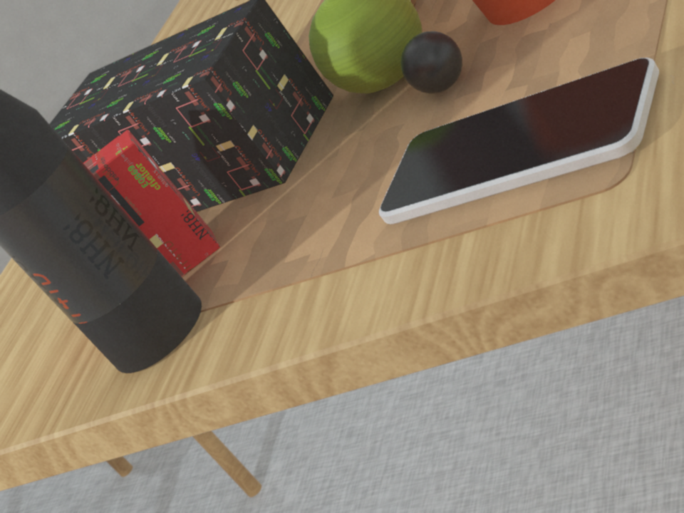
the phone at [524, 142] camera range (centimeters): 60
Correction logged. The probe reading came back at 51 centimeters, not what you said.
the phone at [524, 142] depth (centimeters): 51
